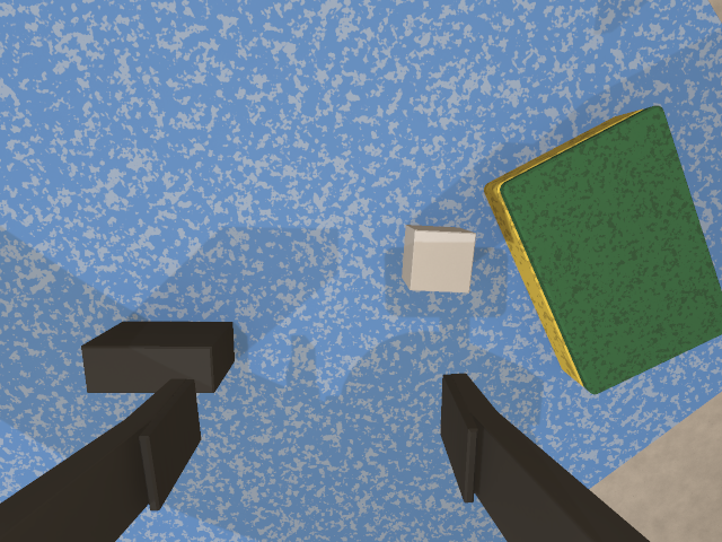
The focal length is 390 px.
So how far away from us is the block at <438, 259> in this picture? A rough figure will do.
17 cm
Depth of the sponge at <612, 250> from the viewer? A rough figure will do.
17 cm
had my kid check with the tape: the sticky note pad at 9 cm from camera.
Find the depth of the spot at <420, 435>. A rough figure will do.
22 cm
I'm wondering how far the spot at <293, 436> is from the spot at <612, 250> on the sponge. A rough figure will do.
18 cm
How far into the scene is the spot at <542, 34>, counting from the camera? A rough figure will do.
18 cm
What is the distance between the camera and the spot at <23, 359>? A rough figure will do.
20 cm
